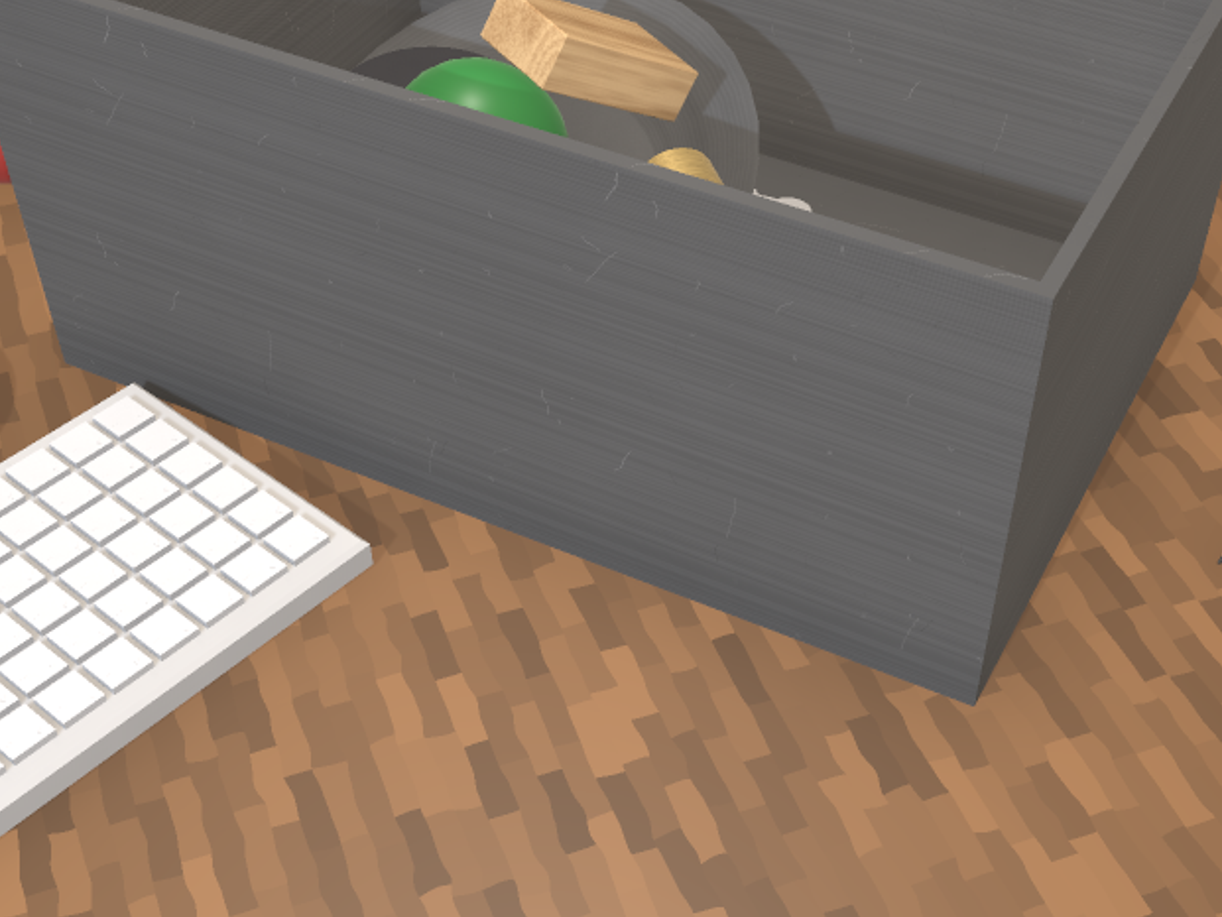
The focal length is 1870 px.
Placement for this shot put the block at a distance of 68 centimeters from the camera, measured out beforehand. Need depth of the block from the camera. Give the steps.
Depth = 68.0 cm, as given
There's nothing to calculate: the depth is 68.0 cm.
